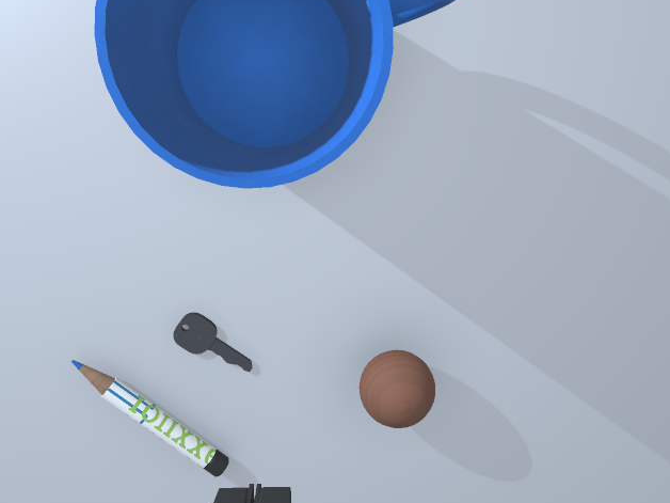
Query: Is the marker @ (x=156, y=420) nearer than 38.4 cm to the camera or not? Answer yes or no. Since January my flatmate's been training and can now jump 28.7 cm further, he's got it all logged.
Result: yes
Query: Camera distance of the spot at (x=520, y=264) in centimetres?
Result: around 31.8 cm
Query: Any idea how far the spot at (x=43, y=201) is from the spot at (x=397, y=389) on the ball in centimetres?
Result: around 19.9 cm
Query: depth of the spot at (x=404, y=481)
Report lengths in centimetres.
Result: around 34.8 cm
